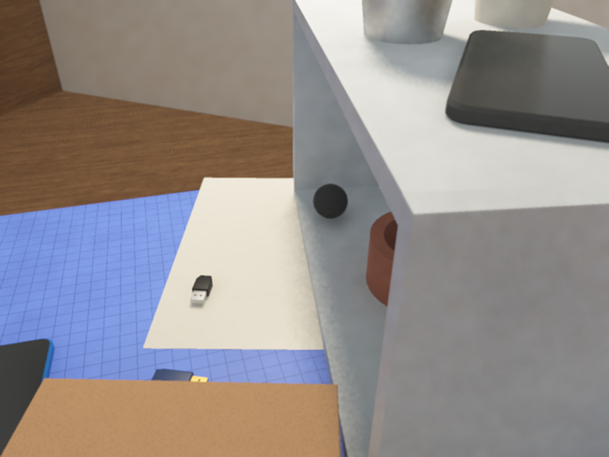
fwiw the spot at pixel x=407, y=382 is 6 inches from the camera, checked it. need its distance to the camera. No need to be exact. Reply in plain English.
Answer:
The depth of the spot at pixel x=407, y=382 is 6 inches.
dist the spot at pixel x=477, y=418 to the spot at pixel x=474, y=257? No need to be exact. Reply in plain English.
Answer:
Between the spot at pixel x=477, y=418 and the spot at pixel x=474, y=257, the distance is 3 inches.
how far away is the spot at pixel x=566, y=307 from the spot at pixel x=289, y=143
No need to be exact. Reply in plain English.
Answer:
The Euclidean distance from the spot at pixel x=289, y=143 to the spot at pixel x=566, y=307 measures 79 inches.
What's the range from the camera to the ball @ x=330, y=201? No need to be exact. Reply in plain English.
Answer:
The ball @ x=330, y=201 sits 16 inches from the camera.
